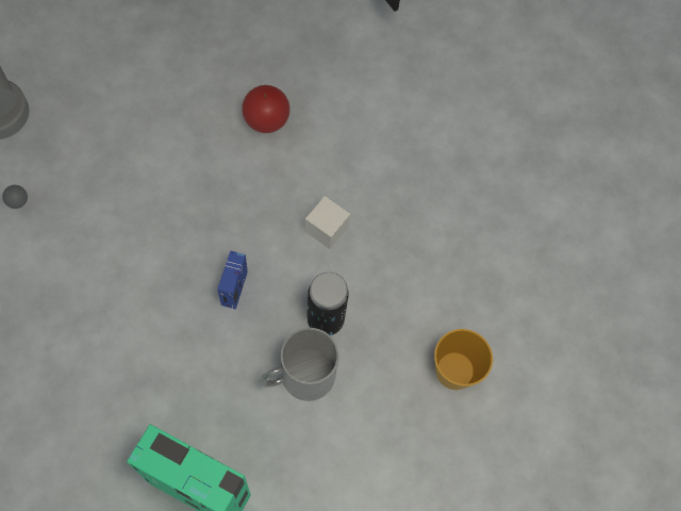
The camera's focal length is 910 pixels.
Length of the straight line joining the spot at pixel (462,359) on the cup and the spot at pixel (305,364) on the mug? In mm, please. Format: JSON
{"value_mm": 252}

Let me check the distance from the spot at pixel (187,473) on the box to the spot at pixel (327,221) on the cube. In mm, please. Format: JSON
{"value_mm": 488}

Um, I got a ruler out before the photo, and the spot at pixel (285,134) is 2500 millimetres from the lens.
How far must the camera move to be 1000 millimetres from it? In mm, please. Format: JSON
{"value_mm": 1500}

